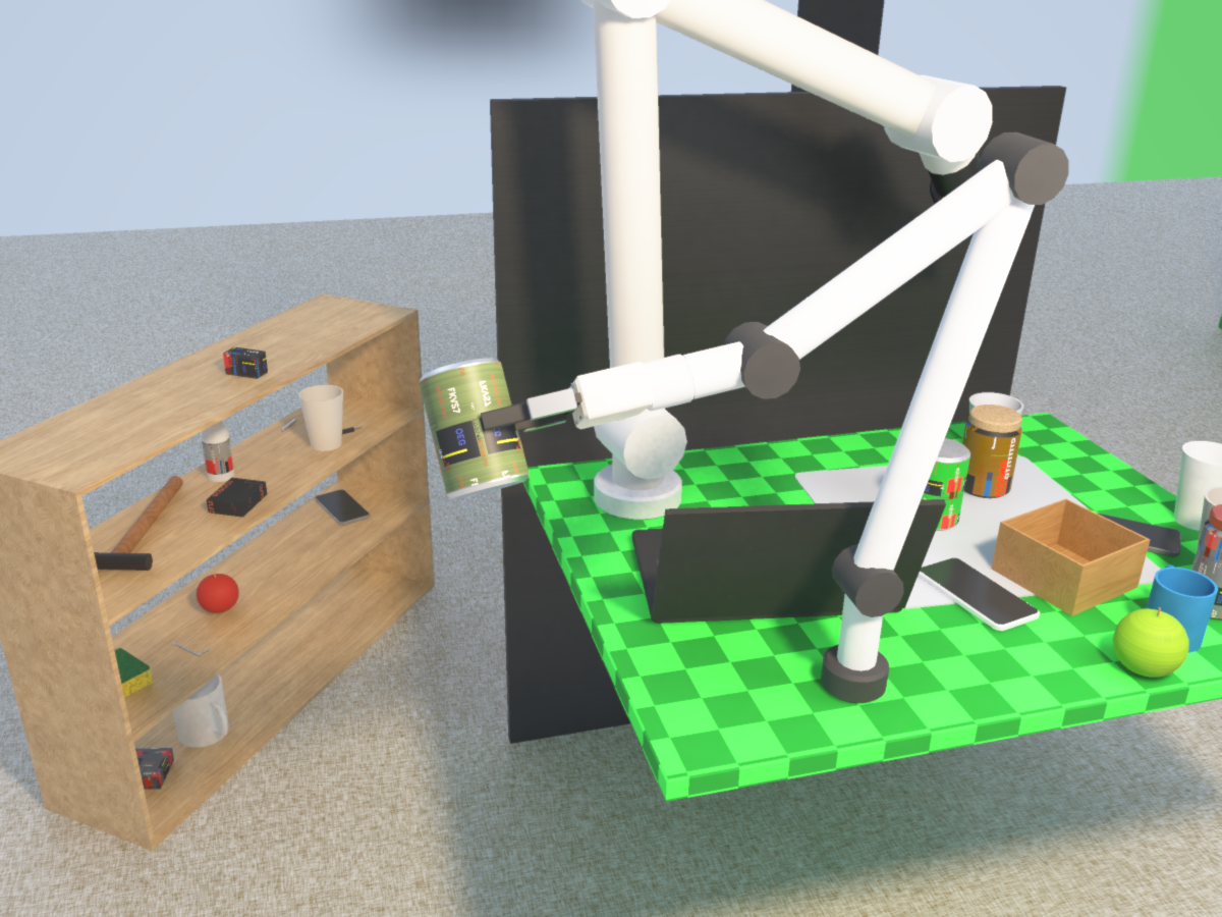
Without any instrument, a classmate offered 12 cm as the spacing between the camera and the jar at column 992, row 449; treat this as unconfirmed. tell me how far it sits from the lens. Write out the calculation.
Actual size ~ 7.0 cm
Edge pixels: (966, 447), (1017, 455)
Apparent size = sqrt((1017 - 966)**2 + (455 - 447)**2) = 52 px
Focal length ~ 1130 px
Depth = focal length * actual size / apparent size = 1130 * 7.0 / 52 = 152.1 cm
